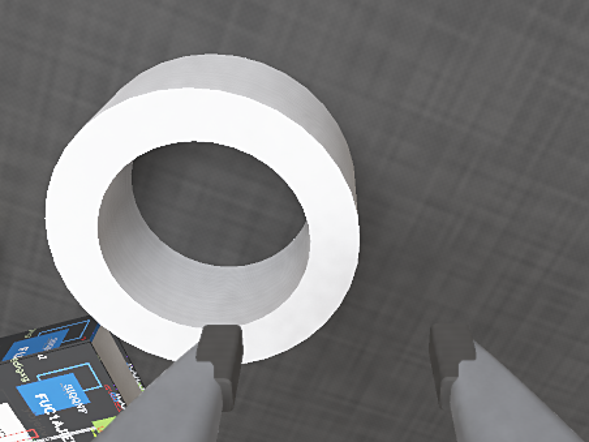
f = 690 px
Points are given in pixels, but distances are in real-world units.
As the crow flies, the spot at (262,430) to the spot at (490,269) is 0.144 meters.
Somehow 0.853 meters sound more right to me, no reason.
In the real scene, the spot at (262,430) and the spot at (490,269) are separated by 0.144 meters, point to point.
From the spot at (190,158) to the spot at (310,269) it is 0.074 meters.
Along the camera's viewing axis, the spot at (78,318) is 0.324 meters out.
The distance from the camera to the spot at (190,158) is 0.288 meters.
